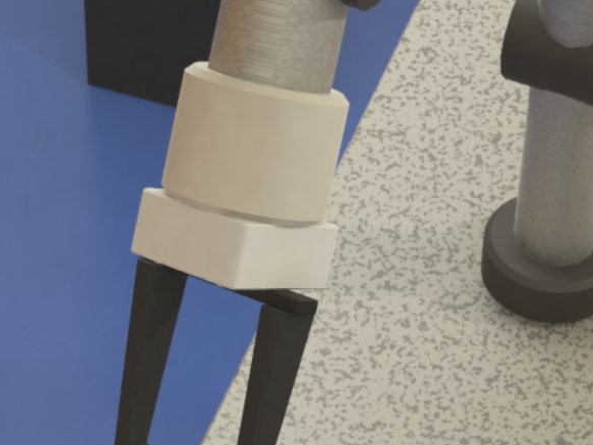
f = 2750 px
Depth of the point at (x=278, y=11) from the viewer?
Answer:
approximately 41.6 inches
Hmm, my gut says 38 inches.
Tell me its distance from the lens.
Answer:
approximately 41.6 inches
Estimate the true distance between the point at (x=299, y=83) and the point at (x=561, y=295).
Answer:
approximately 23.9 inches
